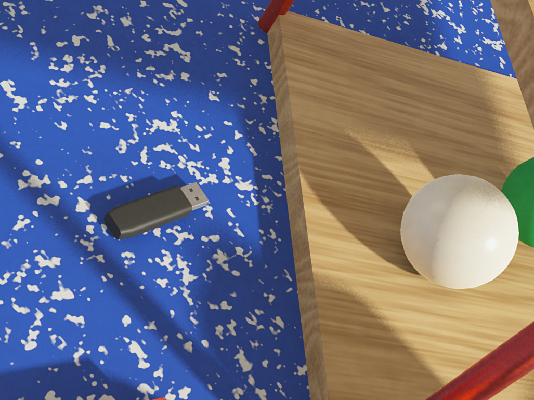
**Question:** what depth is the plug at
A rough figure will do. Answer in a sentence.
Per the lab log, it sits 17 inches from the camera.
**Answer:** The range from the camera to the plug is 17 inches.

